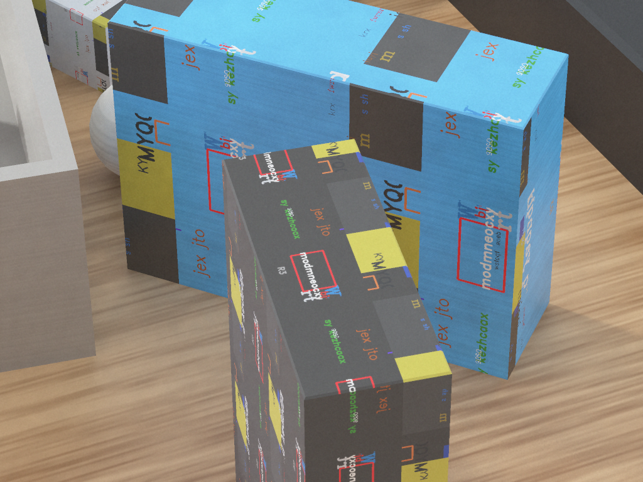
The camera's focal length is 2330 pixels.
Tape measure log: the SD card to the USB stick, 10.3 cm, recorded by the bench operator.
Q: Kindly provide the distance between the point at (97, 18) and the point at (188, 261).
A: 18.2 cm
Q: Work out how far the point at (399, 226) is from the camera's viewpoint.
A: 111.3 cm
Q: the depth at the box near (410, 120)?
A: 106.9 cm
